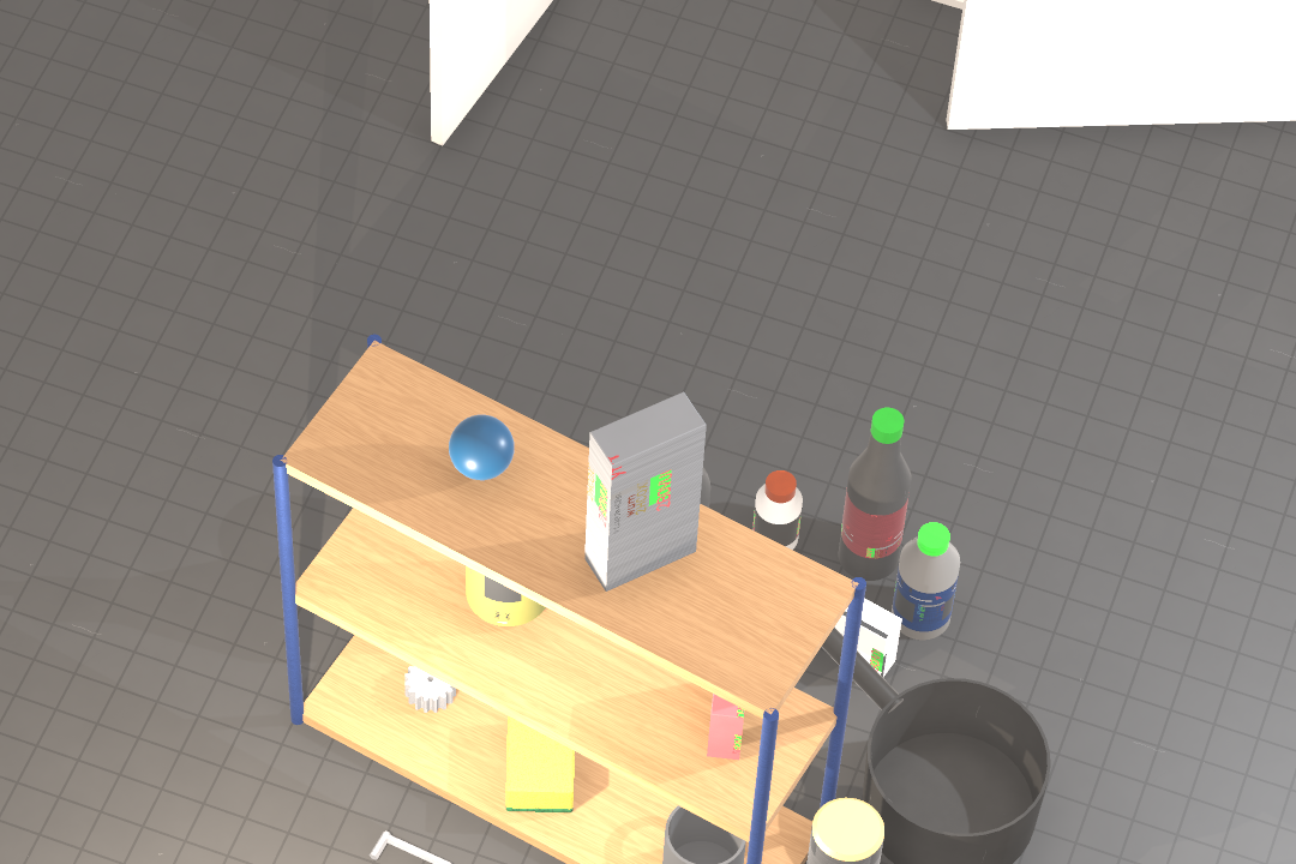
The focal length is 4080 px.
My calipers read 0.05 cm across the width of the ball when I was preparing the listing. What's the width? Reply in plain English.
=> That 0.05 cm doesn't fit this picture. I'd estimate 0.05m.
